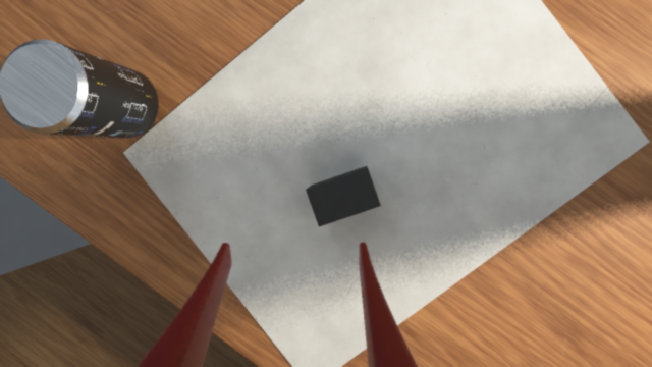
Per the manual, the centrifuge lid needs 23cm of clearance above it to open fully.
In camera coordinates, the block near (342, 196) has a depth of 37cm.
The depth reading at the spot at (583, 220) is 41cm.
